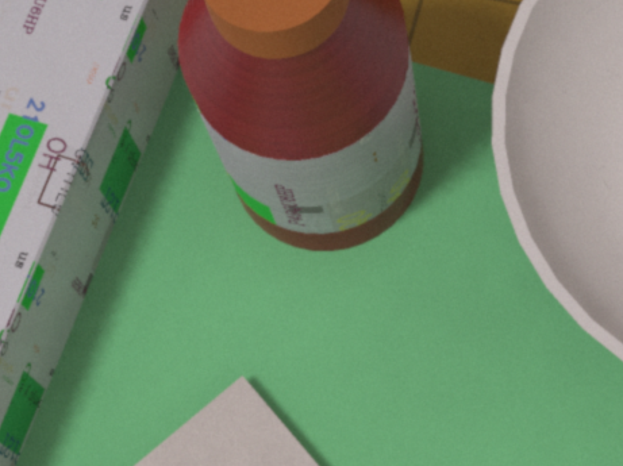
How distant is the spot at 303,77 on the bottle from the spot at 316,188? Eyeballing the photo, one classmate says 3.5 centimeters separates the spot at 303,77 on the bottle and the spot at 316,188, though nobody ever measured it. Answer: 4.5 centimeters
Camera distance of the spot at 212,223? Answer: 44.4 centimeters
